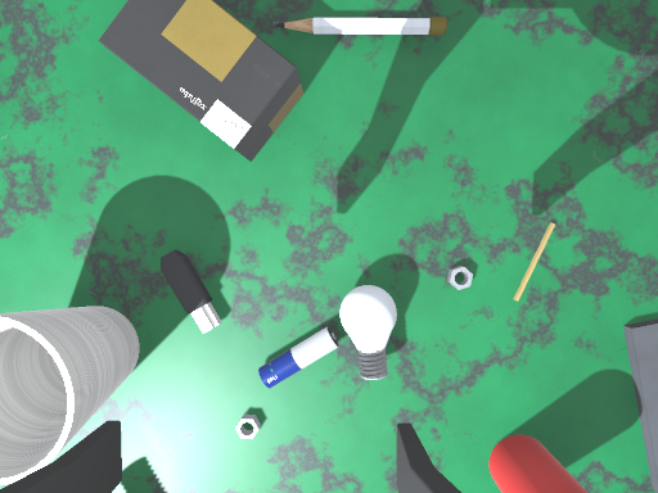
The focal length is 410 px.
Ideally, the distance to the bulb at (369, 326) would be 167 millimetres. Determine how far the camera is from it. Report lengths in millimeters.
227 millimetres.
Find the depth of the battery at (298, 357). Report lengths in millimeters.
248 millimetres.
